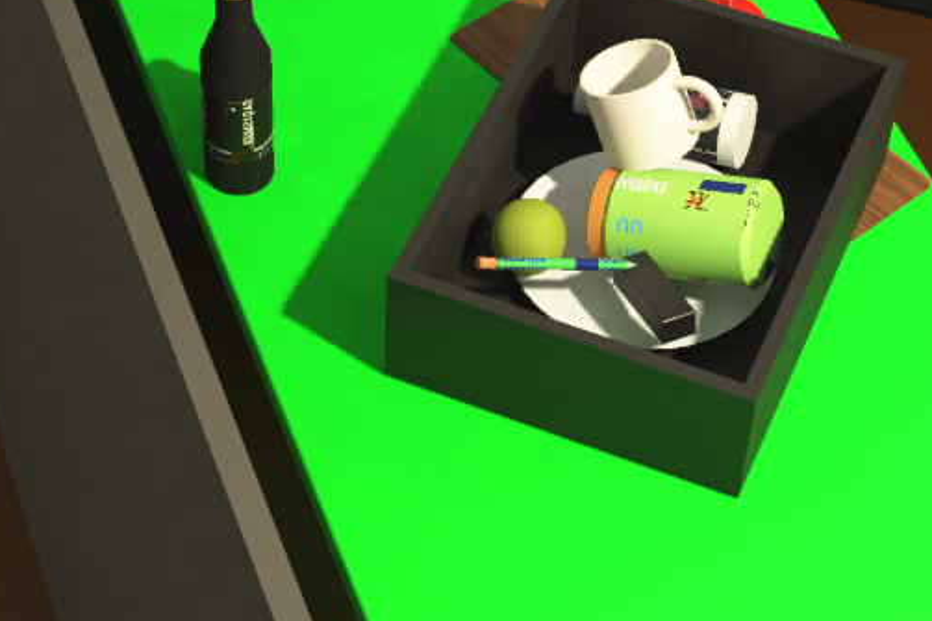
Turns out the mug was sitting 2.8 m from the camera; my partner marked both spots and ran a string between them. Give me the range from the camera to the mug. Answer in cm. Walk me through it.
Distance = 280.0 cm (your figure)
Answer: 280.0 cm
